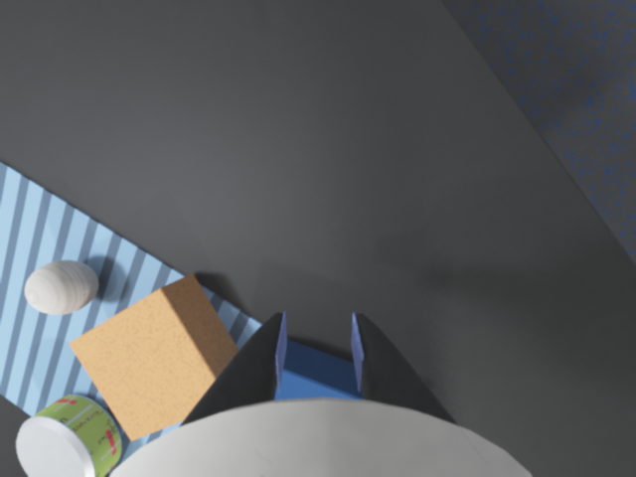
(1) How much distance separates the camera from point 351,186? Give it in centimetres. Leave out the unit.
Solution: 18.1
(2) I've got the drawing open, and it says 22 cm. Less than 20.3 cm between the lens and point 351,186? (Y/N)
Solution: N
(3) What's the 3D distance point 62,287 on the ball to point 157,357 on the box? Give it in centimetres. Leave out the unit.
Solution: 10.8
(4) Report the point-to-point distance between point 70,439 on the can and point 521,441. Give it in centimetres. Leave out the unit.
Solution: 42.9
